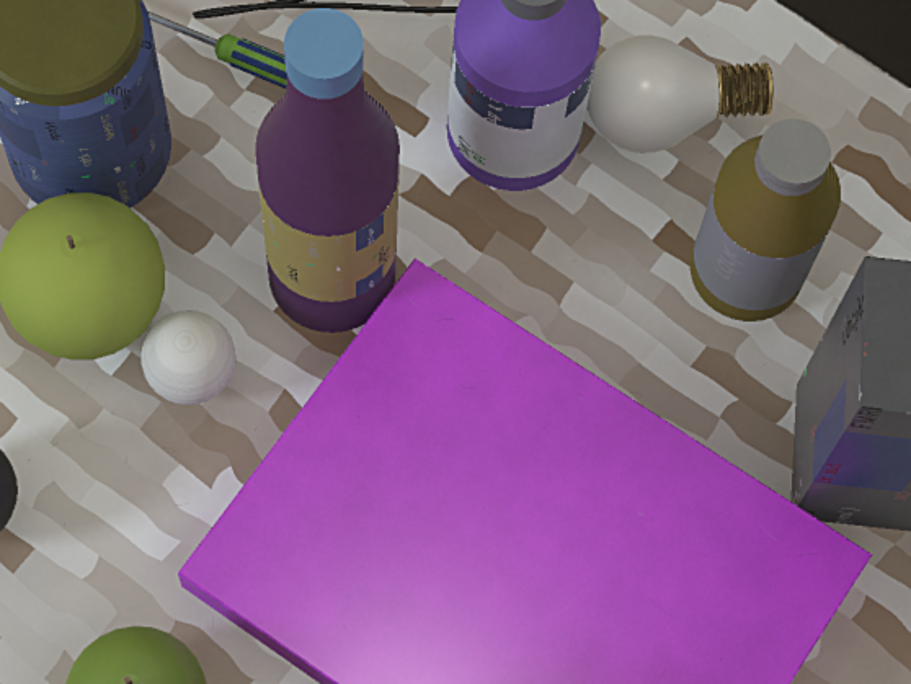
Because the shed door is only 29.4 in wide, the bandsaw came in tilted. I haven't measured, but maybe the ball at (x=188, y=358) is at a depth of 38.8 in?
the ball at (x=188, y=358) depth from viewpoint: 40 in
